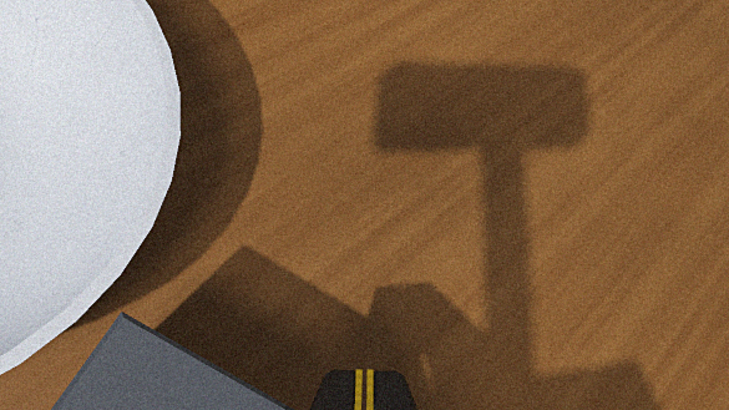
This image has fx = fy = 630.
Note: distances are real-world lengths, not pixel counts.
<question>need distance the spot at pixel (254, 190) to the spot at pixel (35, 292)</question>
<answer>2.7 inches</answer>
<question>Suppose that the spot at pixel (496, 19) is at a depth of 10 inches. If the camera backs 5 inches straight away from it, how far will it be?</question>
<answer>15 inches</answer>
